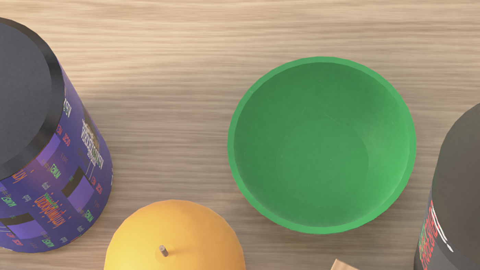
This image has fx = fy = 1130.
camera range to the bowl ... 53.8 centimetres
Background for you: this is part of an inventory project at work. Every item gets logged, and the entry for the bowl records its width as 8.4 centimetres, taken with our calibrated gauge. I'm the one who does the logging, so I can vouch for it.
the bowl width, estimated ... 8.4 centimetres
